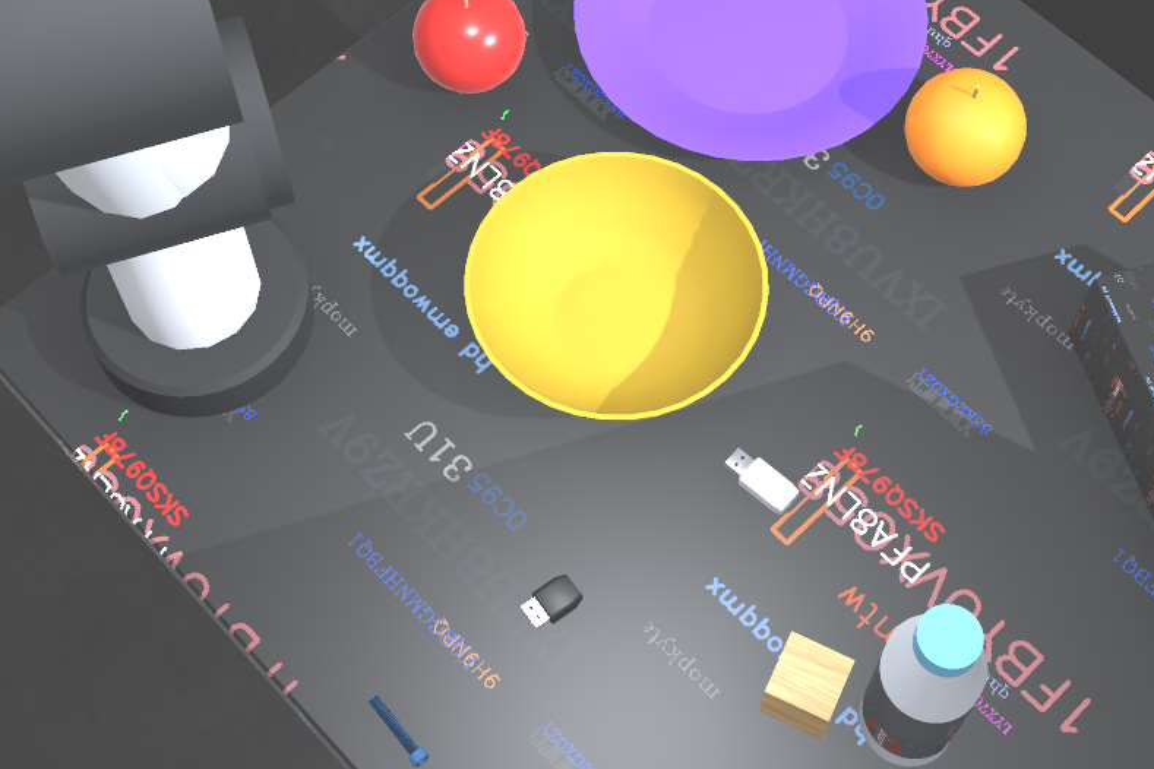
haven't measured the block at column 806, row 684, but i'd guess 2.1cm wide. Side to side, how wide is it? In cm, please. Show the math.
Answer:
Distance ≈ 94.5 cm
Edges: (773, 670), (838, 699)
Span in pixels = √((838 − 773)² + (699 − 670)²) = 71 px
Focal length ≈ 1910 px
Actual span = distance × span in pixels / focal length = 94.5 × 71 / 1910 = 3.5 cm
